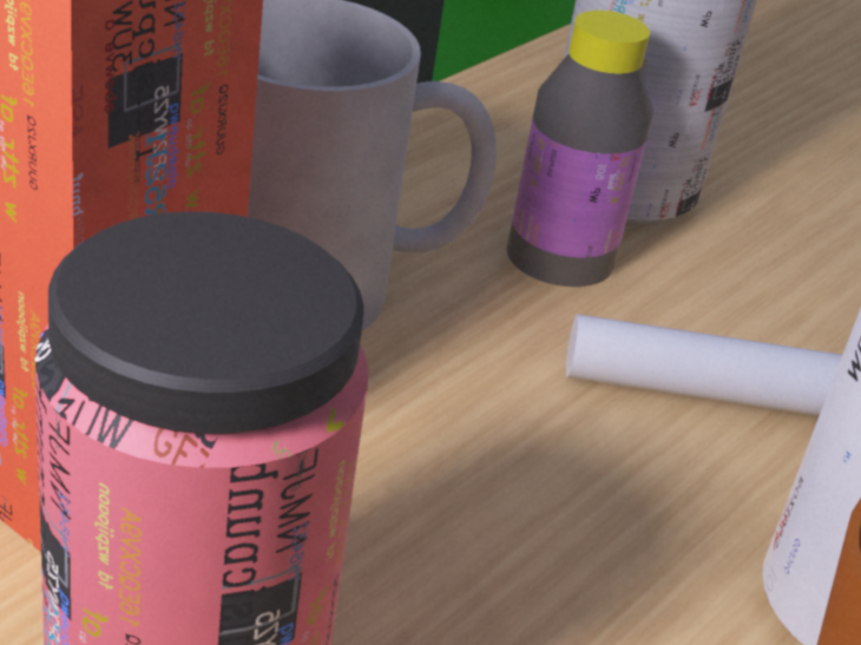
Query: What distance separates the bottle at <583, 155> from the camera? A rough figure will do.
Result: About 0.6 metres.
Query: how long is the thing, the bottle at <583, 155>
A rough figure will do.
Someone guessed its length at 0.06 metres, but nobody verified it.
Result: About 0.11 metres.
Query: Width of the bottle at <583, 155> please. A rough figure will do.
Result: About 0.05 metres.
